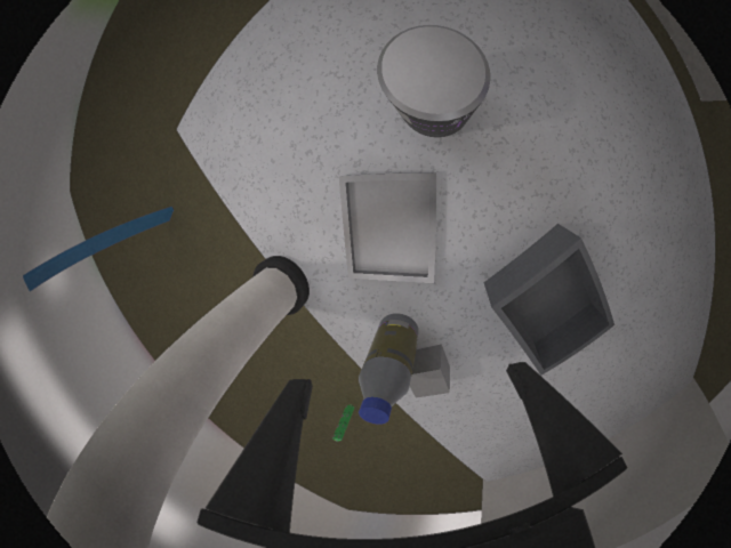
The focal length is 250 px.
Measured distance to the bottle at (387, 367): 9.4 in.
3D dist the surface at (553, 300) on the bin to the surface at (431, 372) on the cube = 7.2 in
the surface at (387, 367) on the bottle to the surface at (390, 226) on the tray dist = 6 in
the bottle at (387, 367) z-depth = 9.4 in
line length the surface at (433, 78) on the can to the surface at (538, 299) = 10.7 in
